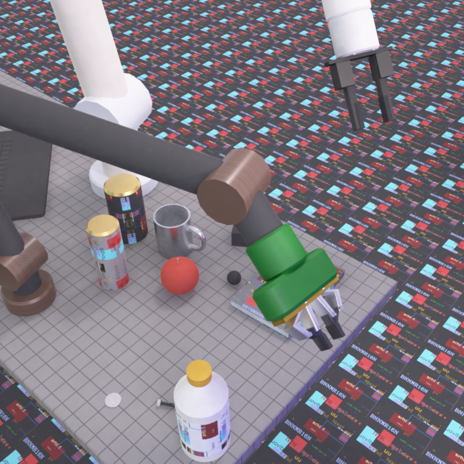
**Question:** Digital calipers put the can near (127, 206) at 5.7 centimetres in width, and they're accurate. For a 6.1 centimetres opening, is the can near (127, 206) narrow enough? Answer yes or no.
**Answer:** yes

